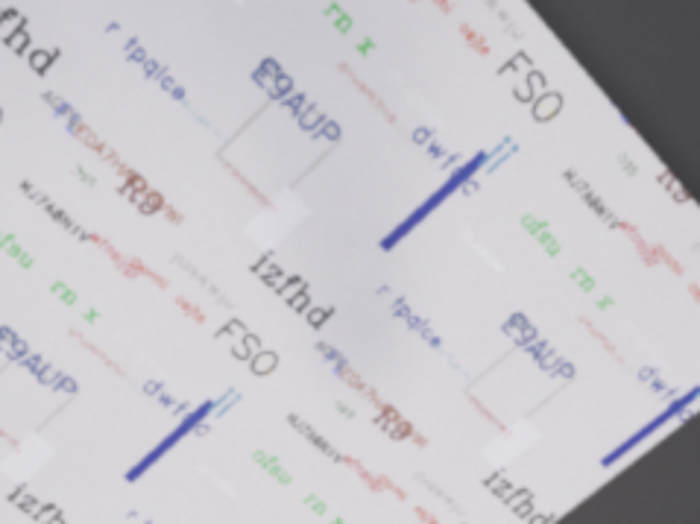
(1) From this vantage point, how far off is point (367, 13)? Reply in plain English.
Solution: 13.8 cm or so.
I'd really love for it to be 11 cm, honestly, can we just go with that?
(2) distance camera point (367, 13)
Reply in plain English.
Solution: I'd say 13.8 cm.
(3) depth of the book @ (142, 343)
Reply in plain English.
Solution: It's about 14.9 cm away.
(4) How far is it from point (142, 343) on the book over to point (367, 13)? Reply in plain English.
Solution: About 5.8 cm.
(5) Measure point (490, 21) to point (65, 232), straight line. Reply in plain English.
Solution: Just about 6.6 cm.
